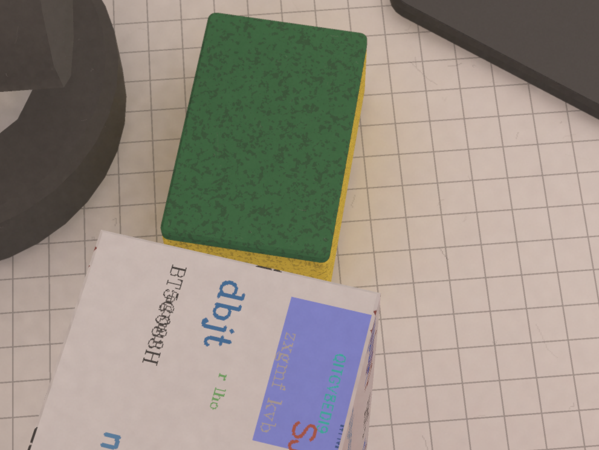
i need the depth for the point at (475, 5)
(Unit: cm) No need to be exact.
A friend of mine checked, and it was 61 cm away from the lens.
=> 61
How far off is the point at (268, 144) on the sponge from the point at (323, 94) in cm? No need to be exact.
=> 3
